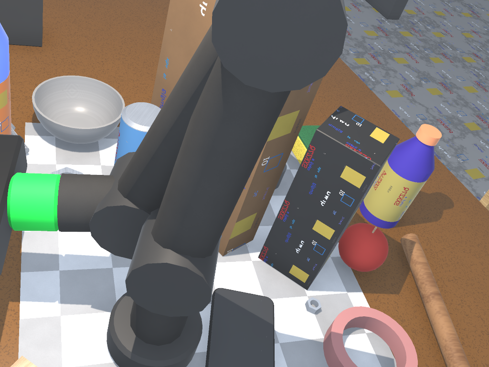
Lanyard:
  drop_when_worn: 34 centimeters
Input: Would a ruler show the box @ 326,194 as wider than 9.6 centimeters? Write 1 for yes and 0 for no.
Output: 0
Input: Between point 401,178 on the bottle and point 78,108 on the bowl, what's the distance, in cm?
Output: 47.1
